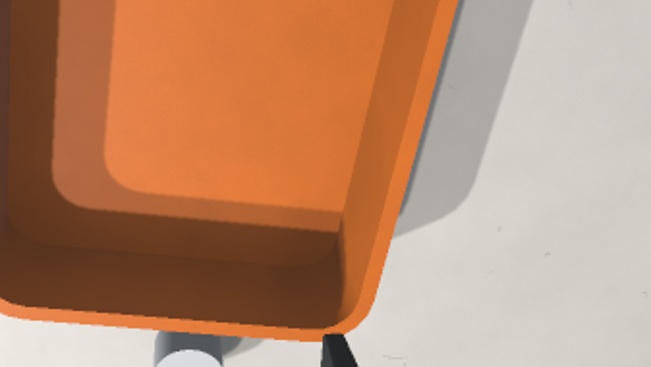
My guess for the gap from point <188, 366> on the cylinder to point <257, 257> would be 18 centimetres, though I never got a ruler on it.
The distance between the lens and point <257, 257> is 32 centimetres.
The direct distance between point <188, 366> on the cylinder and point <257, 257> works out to 6 centimetres.
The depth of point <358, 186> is 30 centimetres.
